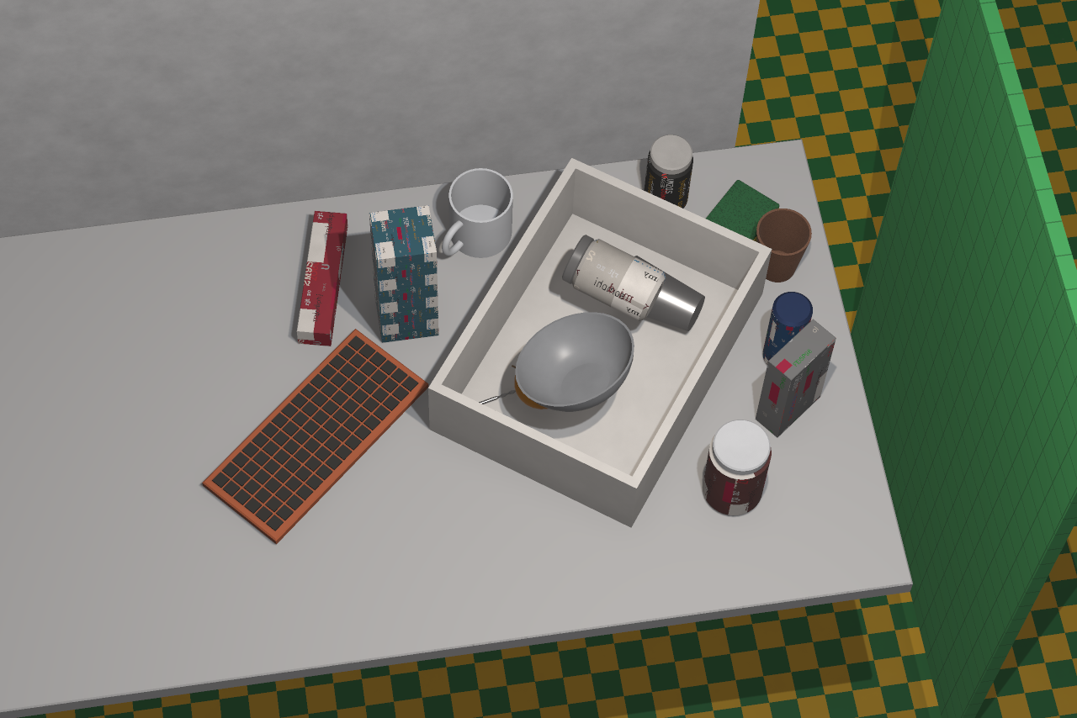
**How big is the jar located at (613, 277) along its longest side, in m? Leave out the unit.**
0.13

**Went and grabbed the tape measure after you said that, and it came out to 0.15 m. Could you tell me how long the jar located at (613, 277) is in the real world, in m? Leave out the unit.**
0.15

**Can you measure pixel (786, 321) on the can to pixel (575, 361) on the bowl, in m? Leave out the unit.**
0.33

